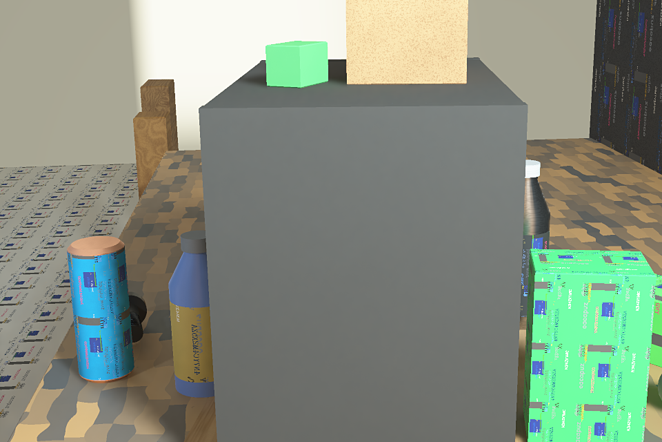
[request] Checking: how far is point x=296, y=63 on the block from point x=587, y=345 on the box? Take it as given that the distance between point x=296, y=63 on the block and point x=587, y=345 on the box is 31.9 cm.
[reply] 31.9 cm.
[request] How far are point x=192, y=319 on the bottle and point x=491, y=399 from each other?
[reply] 29 cm.
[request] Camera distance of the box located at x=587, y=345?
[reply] 72.9 cm.
